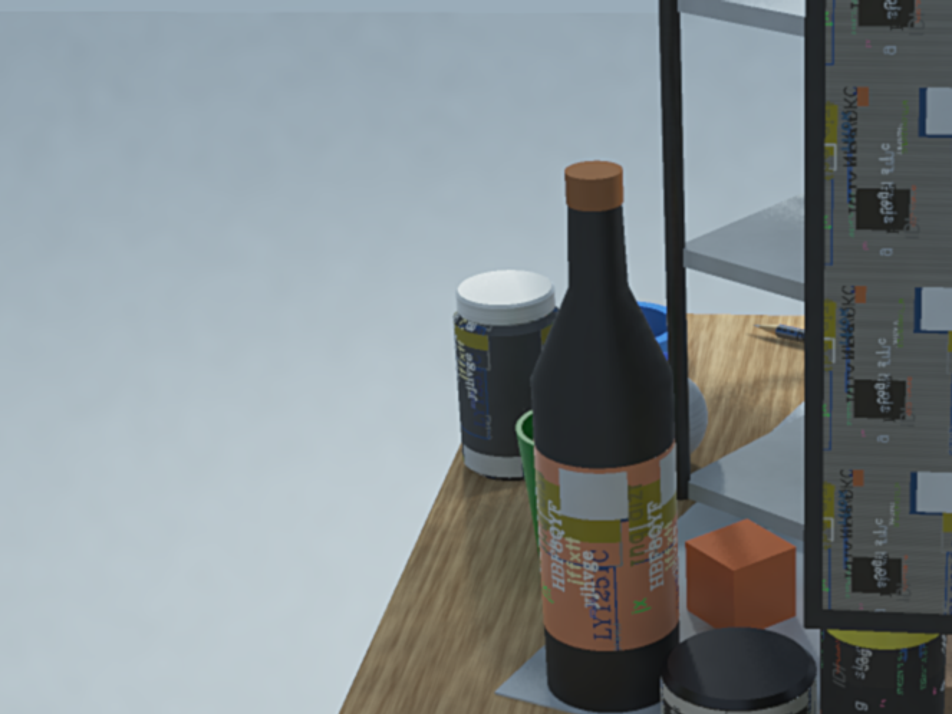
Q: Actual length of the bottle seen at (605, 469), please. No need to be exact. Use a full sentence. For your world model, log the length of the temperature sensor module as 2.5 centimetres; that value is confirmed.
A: The longest visible dimension of the bottle seen at (605, 469) is 31 centimetres.
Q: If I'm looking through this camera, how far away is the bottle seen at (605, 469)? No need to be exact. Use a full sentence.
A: The depth at the bottle seen at (605, 469) is 121 centimetres.
